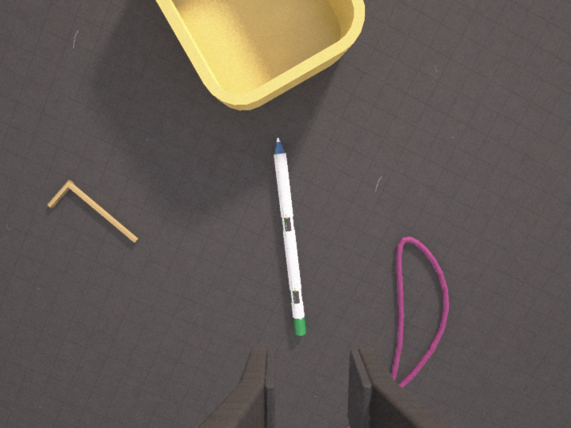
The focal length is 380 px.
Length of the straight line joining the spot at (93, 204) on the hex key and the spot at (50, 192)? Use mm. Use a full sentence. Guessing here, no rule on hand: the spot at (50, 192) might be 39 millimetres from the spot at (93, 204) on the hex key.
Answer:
The Euclidean distance from the spot at (93, 204) on the hex key to the spot at (50, 192) measures 32 millimetres.
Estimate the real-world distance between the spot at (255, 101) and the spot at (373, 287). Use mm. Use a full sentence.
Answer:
The segment joining the spot at (255, 101) and the spot at (373, 287) has a length of 166 millimetres.
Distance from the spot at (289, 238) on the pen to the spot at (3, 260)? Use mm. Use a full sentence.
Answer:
A string stretched from the spot at (289, 238) on the pen to the spot at (3, 260) would measure 208 millimetres.
